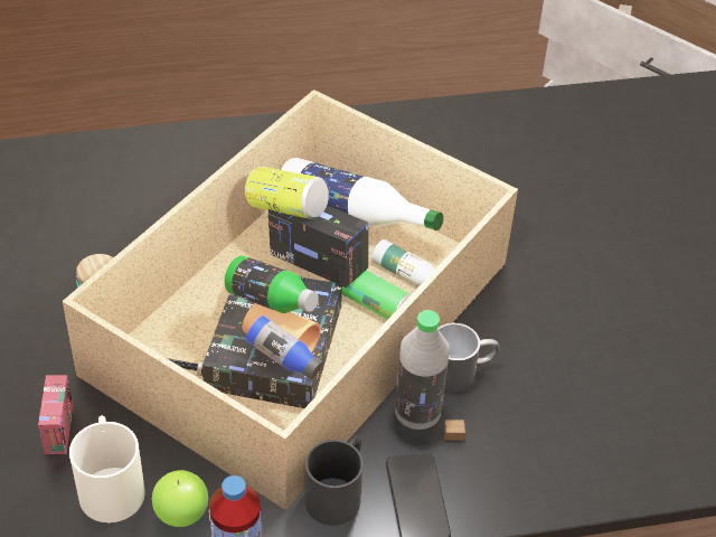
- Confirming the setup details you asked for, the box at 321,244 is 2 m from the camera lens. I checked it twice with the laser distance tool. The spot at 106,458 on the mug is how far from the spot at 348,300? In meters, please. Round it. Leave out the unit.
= 0.5
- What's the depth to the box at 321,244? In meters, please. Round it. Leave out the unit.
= 2
